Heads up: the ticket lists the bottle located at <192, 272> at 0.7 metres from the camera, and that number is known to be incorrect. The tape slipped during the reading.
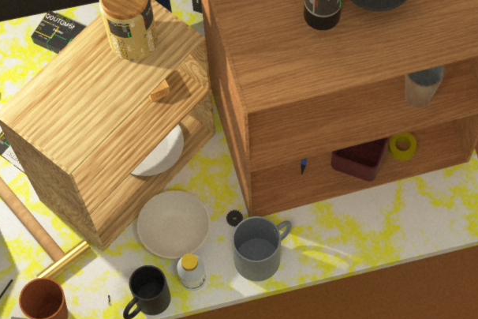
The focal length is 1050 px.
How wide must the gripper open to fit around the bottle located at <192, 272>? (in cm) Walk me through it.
Depth: about 193.6 cm
Edges: (179, 275), (204, 269)
Size in the image = sqrt((204 - 179)^2 + (275 - 269)^2) = 26 px
Real size = depth * size in the image / focal length = 193.6 * 26 / 1050 = 4.8 cm
